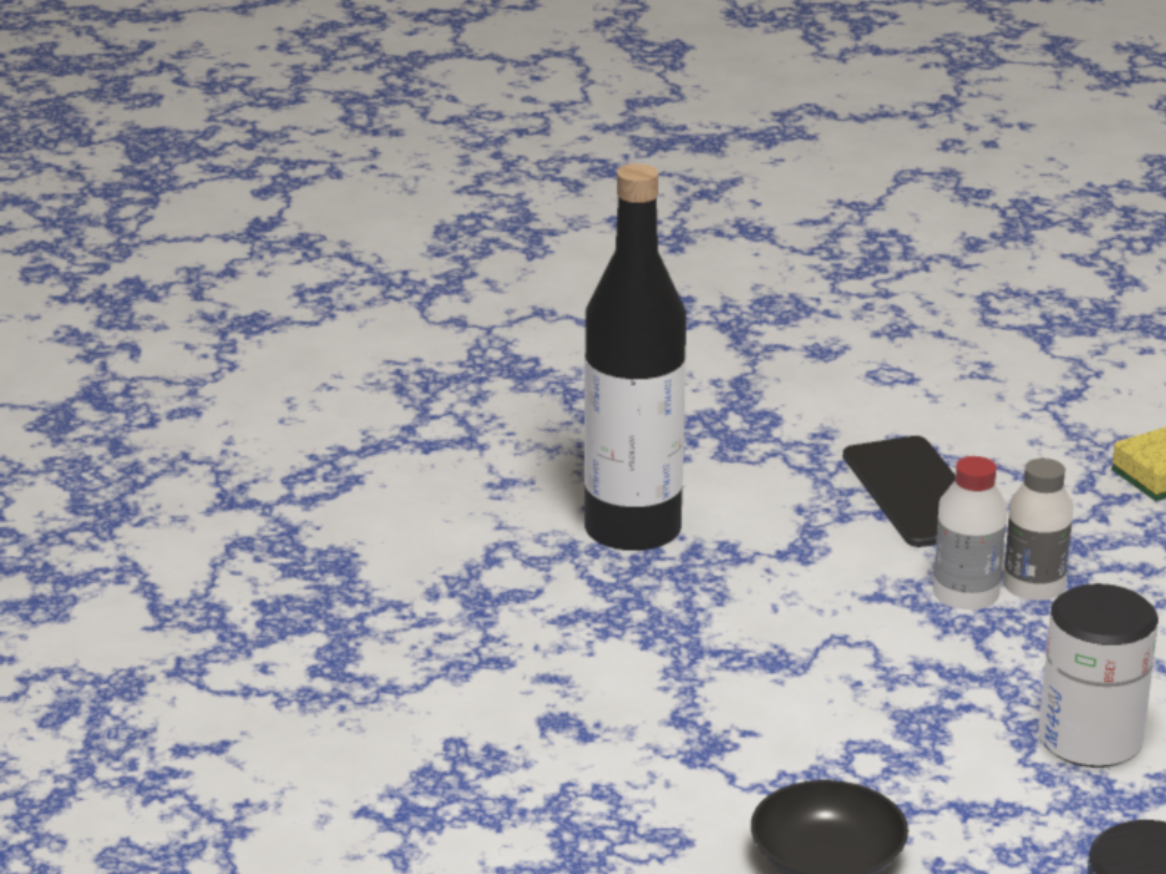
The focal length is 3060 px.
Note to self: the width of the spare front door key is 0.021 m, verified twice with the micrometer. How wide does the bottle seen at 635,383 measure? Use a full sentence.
The width across the bottle seen at 635,383 works out to 0.07 m.

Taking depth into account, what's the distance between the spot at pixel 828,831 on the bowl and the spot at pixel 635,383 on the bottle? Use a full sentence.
Between the spot at pixel 828,831 on the bowl and the spot at pixel 635,383 on the bottle, the distance is 0.41 m.

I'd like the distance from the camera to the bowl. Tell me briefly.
The bowl is at a depth of 2.05 m.

